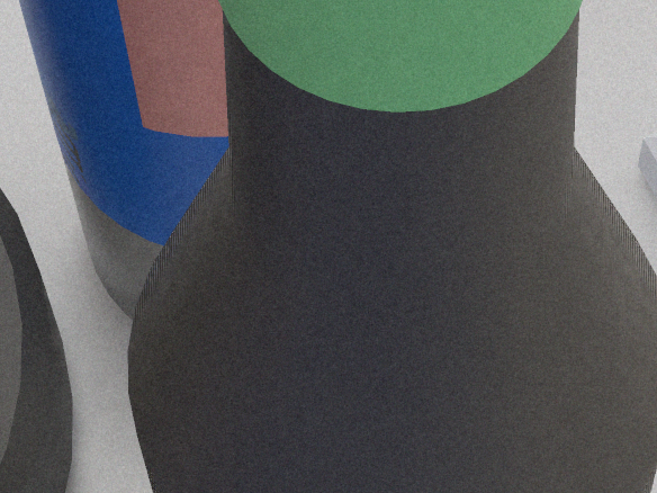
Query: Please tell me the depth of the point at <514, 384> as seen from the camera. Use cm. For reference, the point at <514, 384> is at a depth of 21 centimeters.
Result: 21 centimeters
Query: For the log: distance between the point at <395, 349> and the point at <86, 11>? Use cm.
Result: 11.8 centimeters
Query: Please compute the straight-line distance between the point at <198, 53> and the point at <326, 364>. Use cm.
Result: 10.9 centimeters
